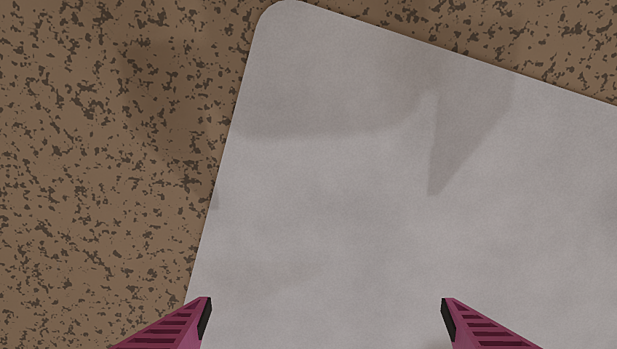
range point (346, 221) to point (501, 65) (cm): 8.6
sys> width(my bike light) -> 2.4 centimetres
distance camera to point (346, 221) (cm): 19
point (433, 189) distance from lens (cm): 18.6
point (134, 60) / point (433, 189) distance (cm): 12.8
